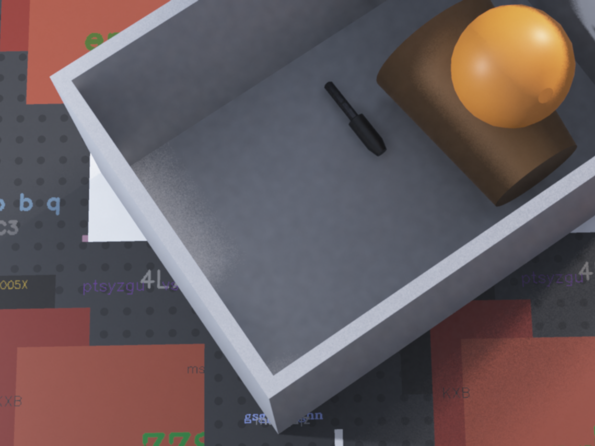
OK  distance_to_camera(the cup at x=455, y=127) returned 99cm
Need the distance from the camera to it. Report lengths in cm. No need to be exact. 99
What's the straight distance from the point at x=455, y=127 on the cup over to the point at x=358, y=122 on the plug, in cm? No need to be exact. 10
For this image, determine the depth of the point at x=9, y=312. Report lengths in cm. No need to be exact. 105
